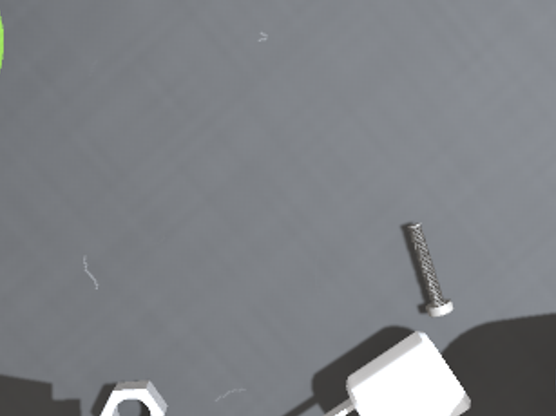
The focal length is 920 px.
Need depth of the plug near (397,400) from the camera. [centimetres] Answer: 24.5 cm
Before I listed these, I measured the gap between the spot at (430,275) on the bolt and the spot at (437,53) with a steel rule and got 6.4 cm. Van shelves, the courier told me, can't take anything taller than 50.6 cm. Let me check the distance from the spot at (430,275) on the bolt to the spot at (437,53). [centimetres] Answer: 6.4 cm
